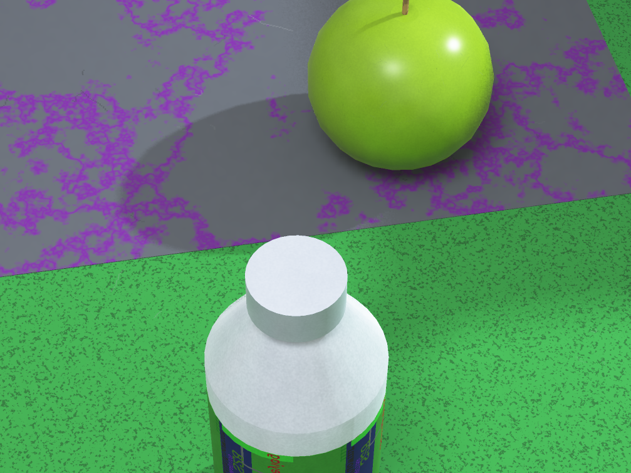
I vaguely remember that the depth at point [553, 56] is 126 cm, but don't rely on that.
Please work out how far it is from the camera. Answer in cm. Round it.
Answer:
66 cm
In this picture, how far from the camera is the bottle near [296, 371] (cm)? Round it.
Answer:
41 cm
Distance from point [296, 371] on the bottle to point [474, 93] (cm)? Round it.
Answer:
20 cm
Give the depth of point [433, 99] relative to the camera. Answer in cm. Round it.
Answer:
56 cm
